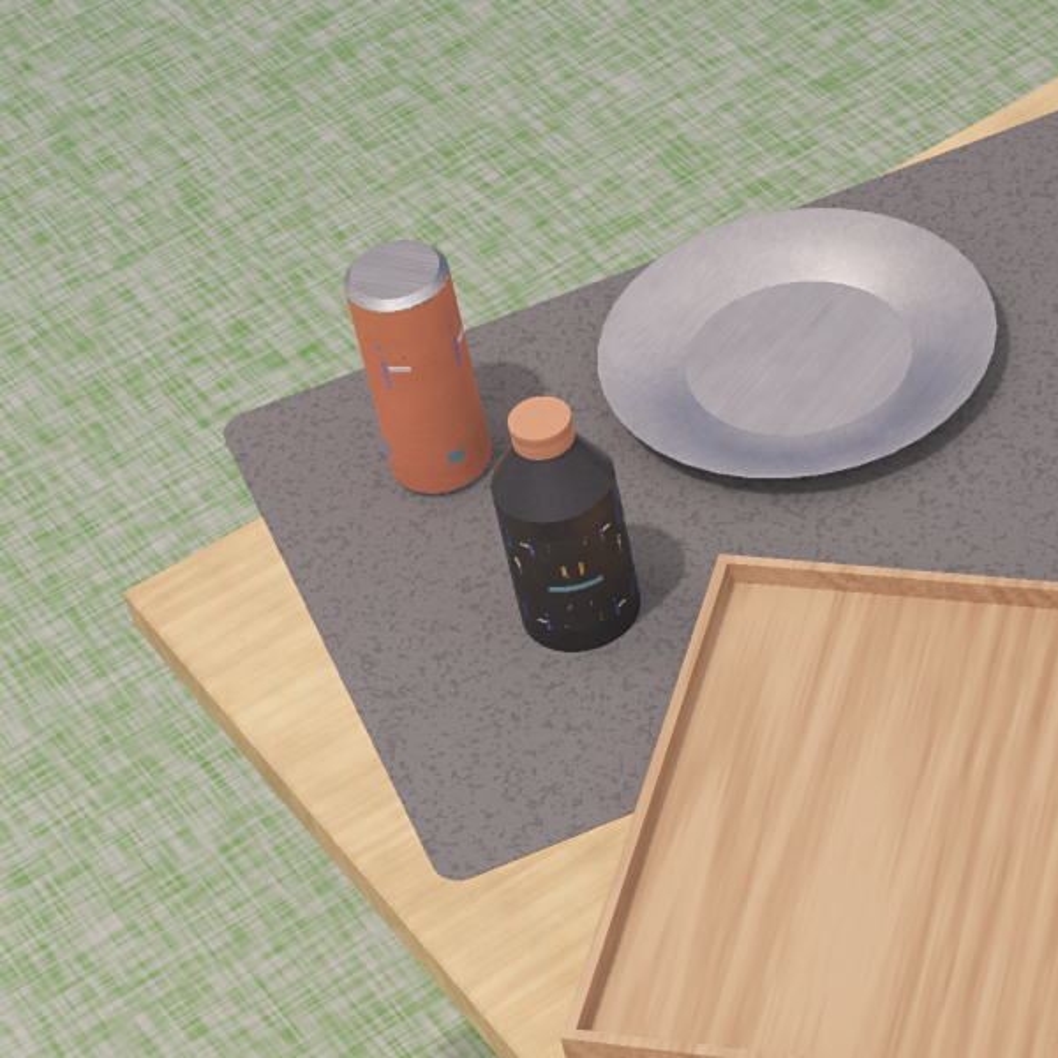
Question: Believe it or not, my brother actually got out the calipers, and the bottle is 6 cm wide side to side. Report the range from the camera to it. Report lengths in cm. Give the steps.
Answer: Real size = 6.0 cm (given)
Edges: (503, 537), (622, 510)
Apparent size = √((622 − 503)² + (537 − 510)²) = 122 px
Focal length ≈ 3610 px
Depth = focal length × real size / apparent size = 3610 × 6.0 / 122 = 177.5 cm
